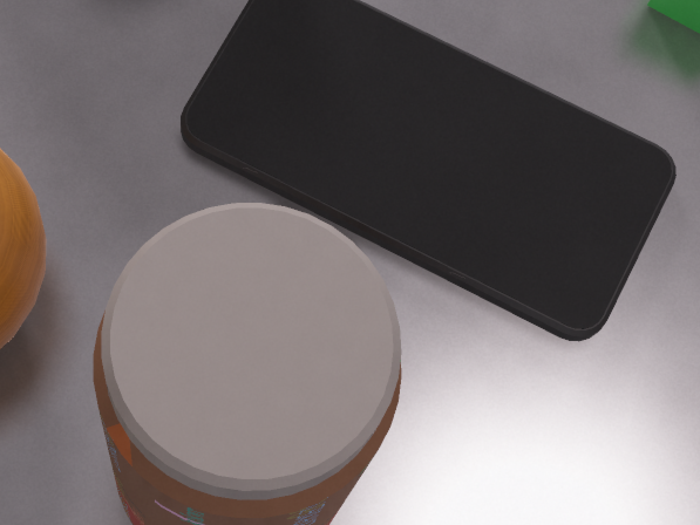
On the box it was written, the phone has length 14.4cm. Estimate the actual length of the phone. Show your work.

Real size ≈ 14.4 cm, as given
So the length is 14.4 cm.
